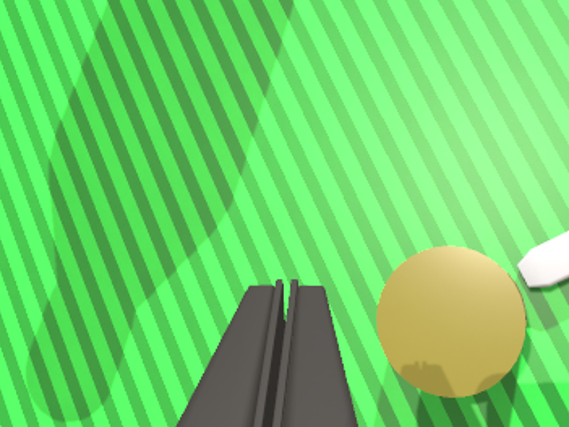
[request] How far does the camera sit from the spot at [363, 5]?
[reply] Close to 286 mm.
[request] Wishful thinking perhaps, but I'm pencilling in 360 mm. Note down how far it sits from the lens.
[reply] Somewhere near 286 mm.
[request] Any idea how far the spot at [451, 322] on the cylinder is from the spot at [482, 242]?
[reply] About 48 mm.
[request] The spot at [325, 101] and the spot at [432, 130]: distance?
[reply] Straight line: 40 mm.
